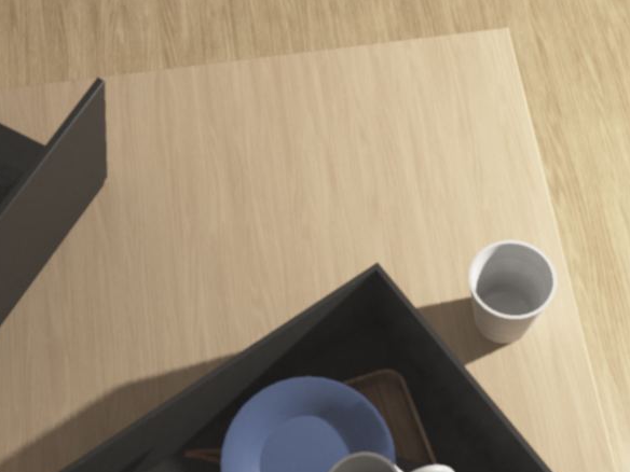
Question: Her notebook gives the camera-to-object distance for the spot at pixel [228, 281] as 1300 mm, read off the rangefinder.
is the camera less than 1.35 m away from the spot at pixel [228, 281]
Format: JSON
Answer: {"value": true}

